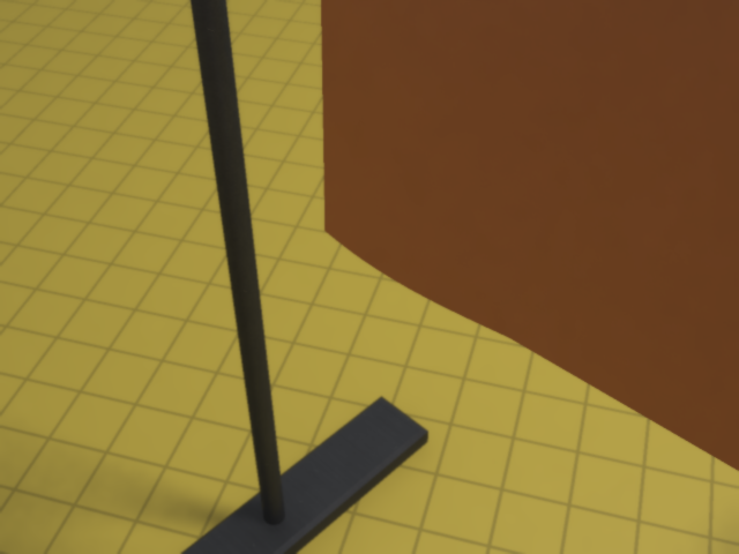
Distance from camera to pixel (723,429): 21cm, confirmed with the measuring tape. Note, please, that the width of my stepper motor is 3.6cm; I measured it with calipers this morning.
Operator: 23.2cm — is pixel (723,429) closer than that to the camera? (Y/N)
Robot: Y.
